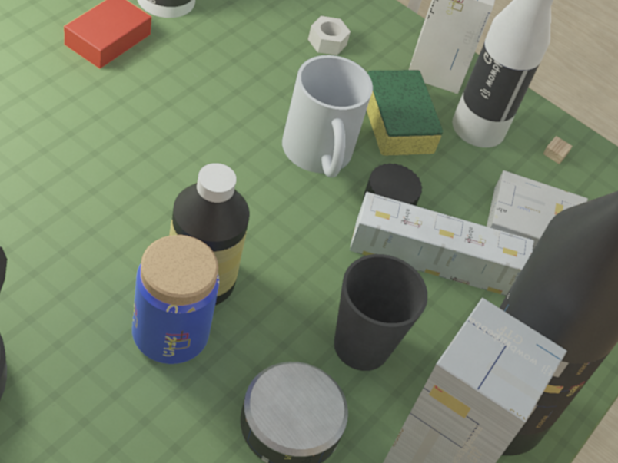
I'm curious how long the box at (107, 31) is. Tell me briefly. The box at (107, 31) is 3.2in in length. The true length of the box at (107, 31), not its pixel size, is 3.2in.
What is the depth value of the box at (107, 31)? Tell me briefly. Along the camera's viewing axis, the box at (107, 31) is 40.5in out.
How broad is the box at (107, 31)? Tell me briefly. The span of the box at (107, 31) from edge to edge is 2.2in.
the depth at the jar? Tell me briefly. The camera sees the jar at a depth of 30in.
